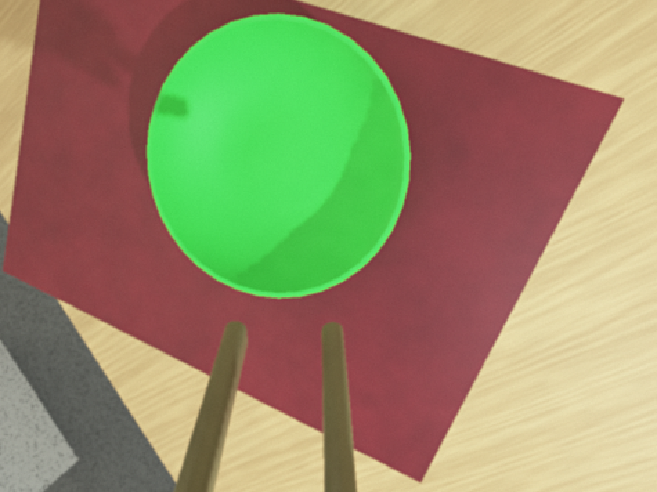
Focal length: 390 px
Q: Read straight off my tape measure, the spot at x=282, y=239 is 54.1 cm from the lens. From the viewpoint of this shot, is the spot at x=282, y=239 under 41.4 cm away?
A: no
